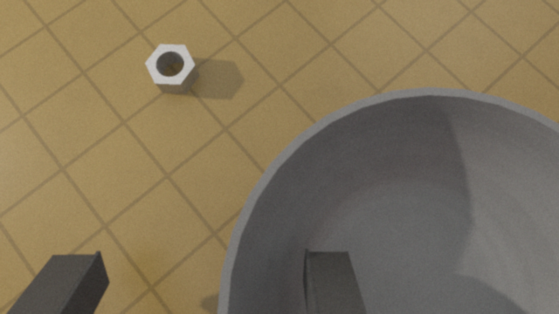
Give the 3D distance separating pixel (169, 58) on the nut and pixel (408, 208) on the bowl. About 126 mm.
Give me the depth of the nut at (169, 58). About 154 mm.
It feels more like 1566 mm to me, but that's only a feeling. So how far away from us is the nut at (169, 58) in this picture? About 154 mm.
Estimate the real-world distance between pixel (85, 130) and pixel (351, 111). About 119 mm.
